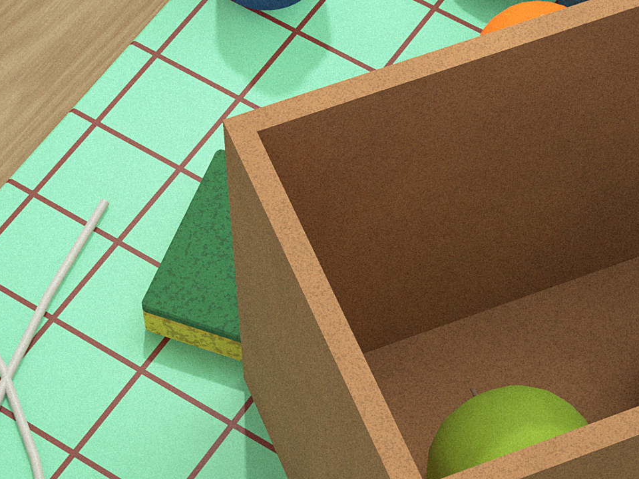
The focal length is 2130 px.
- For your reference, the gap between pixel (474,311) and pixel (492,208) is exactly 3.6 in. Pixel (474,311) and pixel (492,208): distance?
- 3.6 in
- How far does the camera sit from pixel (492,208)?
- 39.8 in
